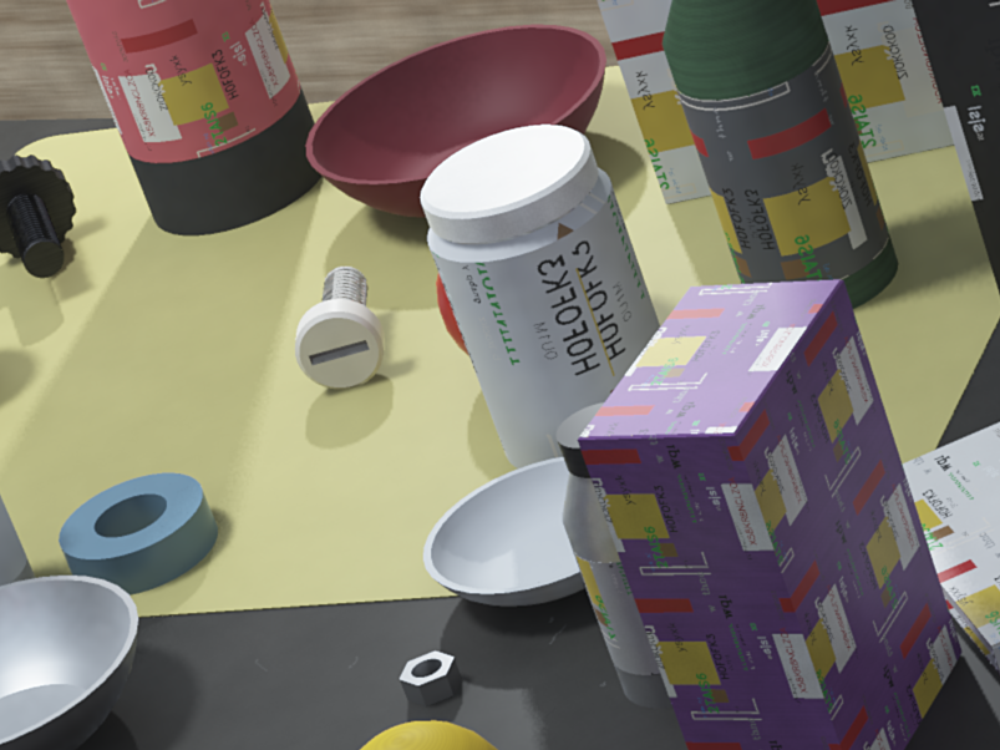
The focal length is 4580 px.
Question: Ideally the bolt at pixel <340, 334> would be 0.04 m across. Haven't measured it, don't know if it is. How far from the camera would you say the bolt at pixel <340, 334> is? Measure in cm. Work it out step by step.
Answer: True size ≈ 3.6 cm
Edges: (298, 328), (381, 328)
Size in pixels = 381 − 298 = 83 px
Distance = focal length × true size / size in pixels = 4580 × 3.6 / 83 = 198.7 cm
